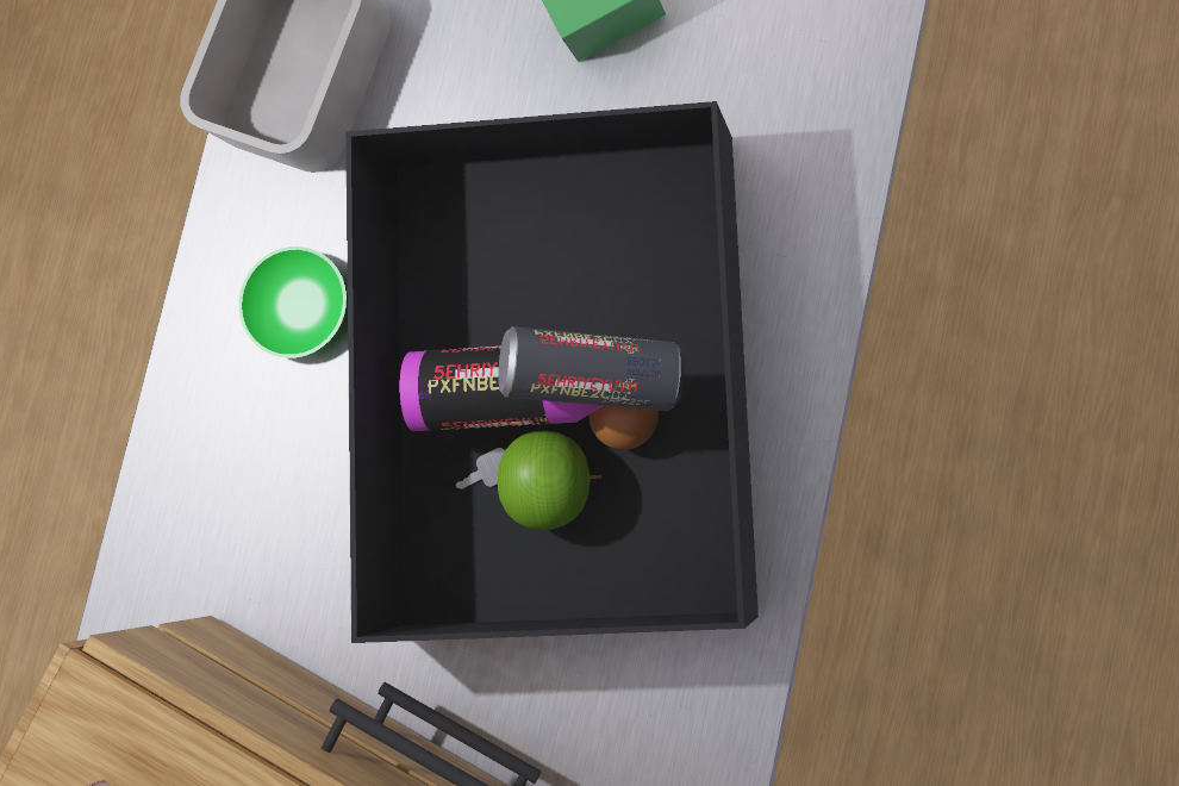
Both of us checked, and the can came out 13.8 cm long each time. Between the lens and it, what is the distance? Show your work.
True size = 13.8 cm (given)
Endpoints: (499, 361), (683, 378)
Apparent size = √((683 − 499)² + (378 − 361)²) = 185 px
Focal length ≈ 1550 px
Distance from the camera = focal length × true size ÷ apparent size = 1550 × 13.8 ÷ 185 = 115.6 cm
